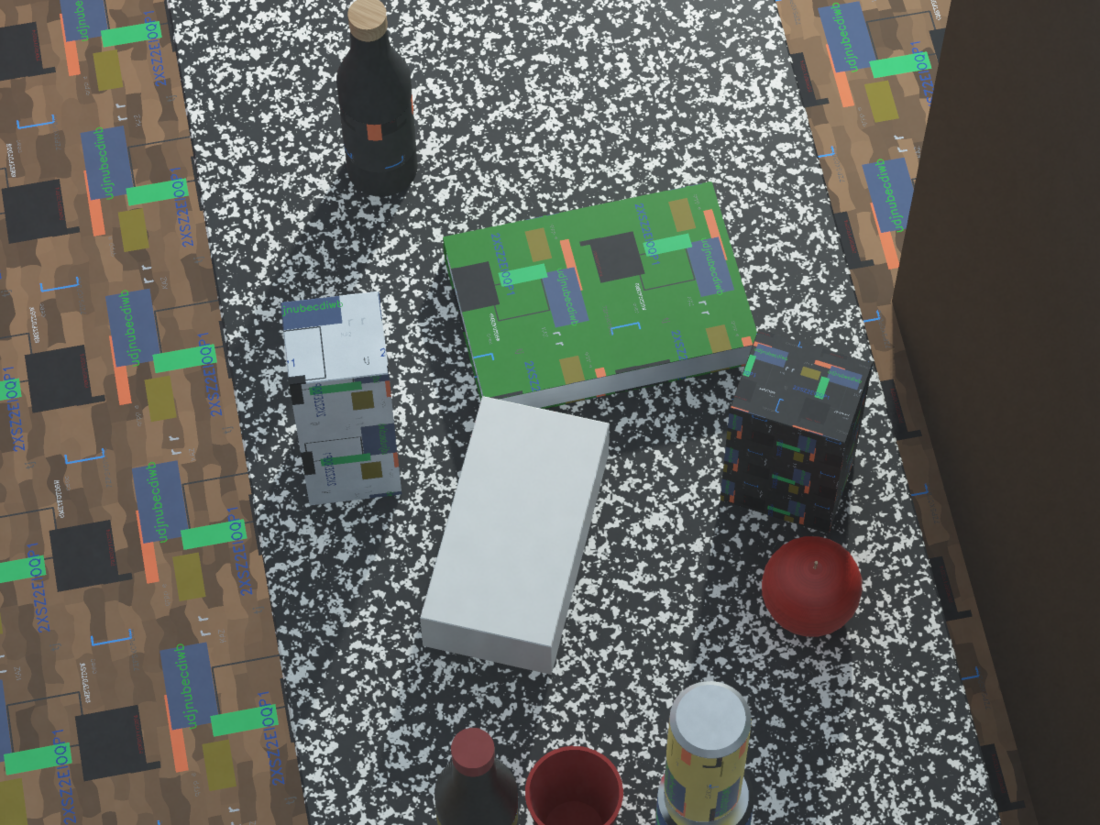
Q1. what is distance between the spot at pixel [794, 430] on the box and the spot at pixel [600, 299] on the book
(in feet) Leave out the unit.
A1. 0.9

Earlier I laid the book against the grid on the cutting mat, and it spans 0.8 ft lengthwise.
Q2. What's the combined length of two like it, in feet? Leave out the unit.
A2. 1.6

